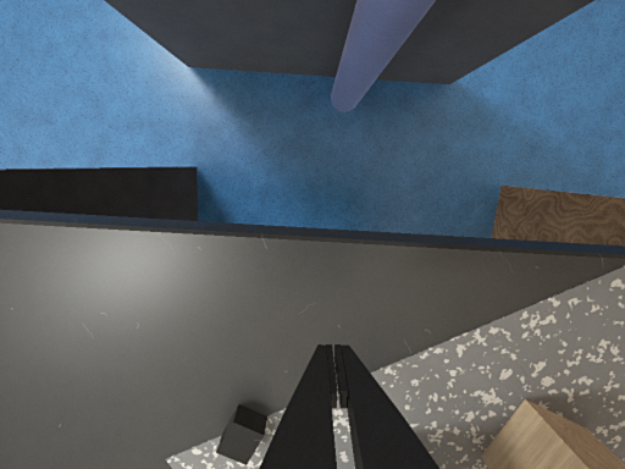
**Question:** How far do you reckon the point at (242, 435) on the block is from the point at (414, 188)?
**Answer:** ~99.1 centimeters

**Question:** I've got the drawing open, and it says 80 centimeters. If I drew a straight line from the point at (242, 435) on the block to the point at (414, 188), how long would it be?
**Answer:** 80 centimeters

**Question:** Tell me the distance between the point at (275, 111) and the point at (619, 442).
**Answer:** ~81.4 centimeters

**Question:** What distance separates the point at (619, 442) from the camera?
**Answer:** ~16.3 centimeters

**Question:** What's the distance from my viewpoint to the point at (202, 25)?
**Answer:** ~52.7 centimeters

